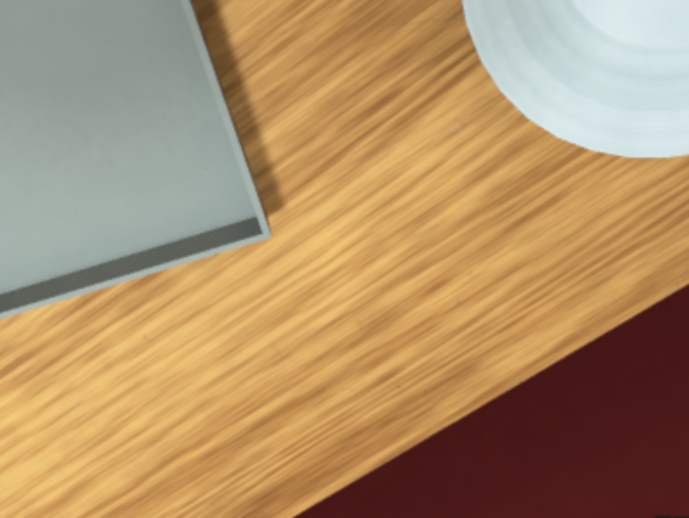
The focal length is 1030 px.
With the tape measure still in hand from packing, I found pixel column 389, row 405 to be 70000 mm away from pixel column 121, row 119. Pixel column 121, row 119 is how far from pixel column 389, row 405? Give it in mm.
About 227 mm, going by the photo. Is 70000 mm a typo?

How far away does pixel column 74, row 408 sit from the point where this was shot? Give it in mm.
537 mm

